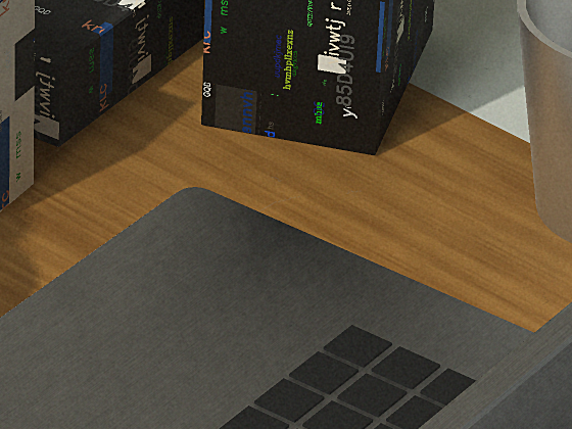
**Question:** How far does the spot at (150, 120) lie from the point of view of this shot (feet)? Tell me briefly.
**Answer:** The spot at (150, 120) has a depth from the camera of 4.8 feet.

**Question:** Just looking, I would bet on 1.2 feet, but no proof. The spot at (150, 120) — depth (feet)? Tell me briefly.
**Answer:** Seen from the camera, the spot at (150, 120) lies at a depth of 4.8 feet.

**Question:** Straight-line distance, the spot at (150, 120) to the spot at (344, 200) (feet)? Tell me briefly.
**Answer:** From the spot at (150, 120) to the spot at (344, 200) it is 0.3 feet.

